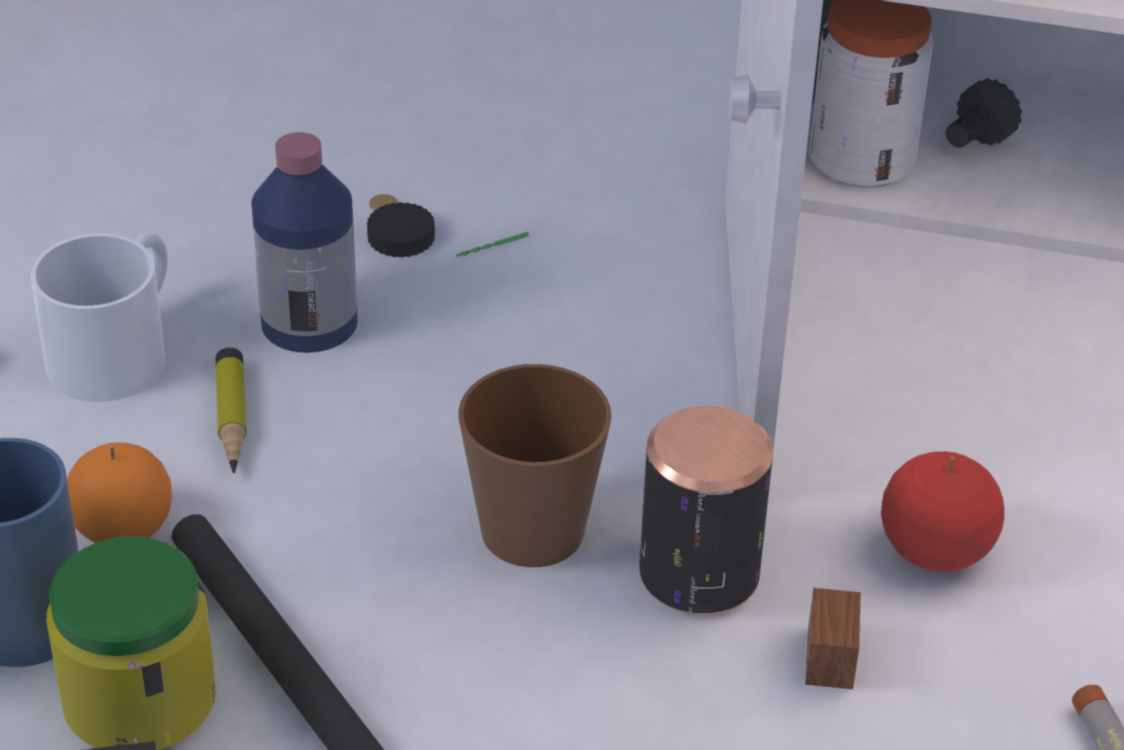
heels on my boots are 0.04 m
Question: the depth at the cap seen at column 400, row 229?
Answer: 1.66 m

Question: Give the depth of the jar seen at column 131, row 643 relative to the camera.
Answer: 1.25 m

